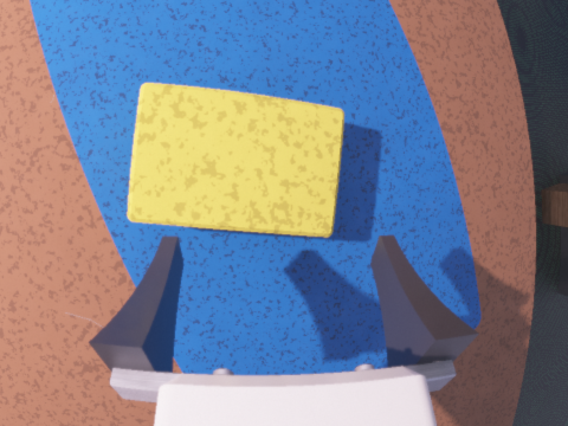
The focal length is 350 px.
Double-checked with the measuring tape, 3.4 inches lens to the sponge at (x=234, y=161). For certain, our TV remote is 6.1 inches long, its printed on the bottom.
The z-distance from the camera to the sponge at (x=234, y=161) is 3.4 inches.
